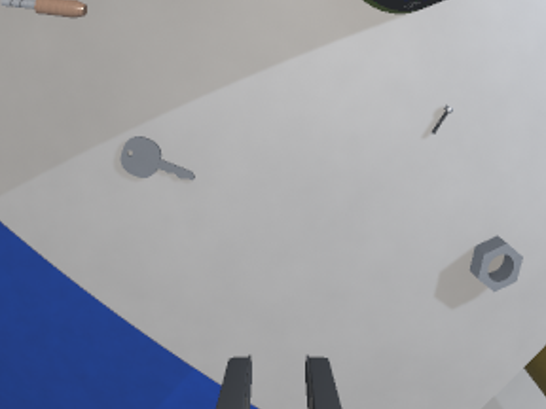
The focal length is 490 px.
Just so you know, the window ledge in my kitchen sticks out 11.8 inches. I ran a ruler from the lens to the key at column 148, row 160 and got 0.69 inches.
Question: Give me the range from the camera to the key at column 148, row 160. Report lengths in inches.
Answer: 0.69 inches can't be right. It looks like about 12 inches.

